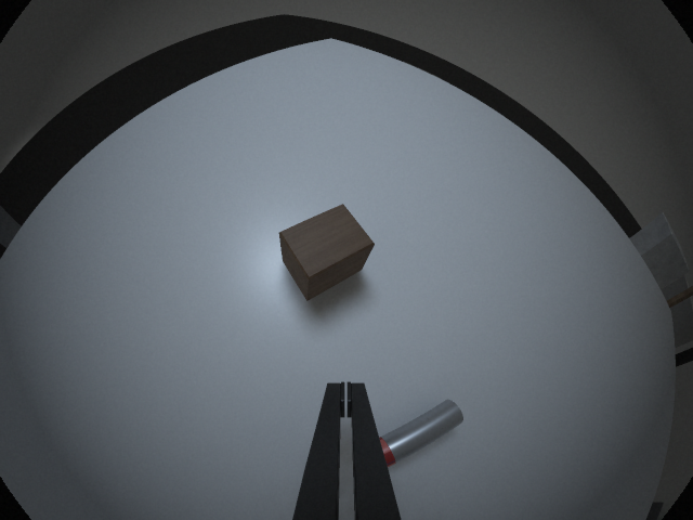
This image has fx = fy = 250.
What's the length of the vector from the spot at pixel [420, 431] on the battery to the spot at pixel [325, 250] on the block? 12.5 centimetres
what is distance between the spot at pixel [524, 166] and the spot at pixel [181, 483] 55.3 centimetres
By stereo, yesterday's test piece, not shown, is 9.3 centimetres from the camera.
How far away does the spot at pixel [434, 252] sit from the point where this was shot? 21 centimetres
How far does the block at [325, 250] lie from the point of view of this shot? 14.7 centimetres
